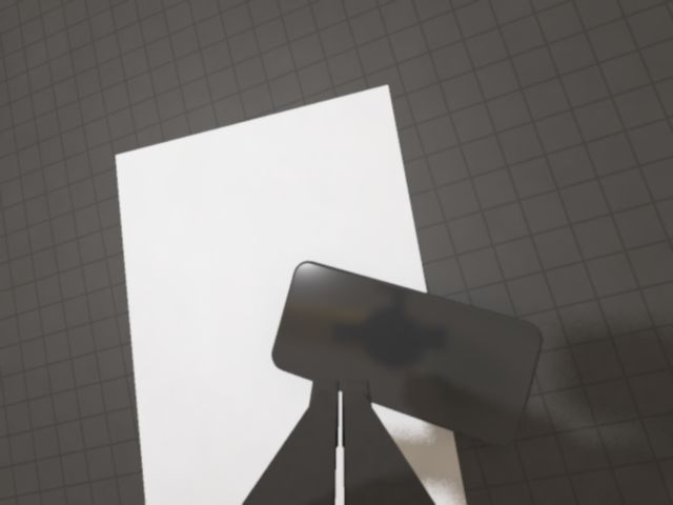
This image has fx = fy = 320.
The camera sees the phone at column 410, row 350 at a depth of 187 millimeters.
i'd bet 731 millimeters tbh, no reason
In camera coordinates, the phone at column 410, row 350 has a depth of 187 millimeters.
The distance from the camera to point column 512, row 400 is 176 millimeters.
